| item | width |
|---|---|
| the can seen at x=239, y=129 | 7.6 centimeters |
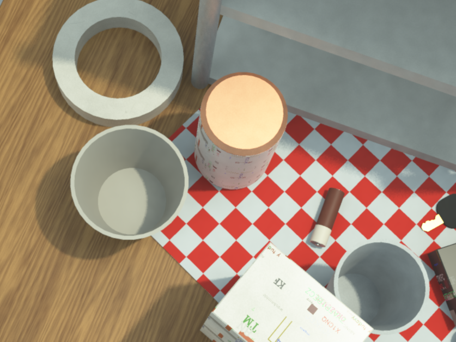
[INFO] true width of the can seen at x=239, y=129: 7.6 centimeters.
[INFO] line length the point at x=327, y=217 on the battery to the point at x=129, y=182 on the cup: 20.8 centimeters.
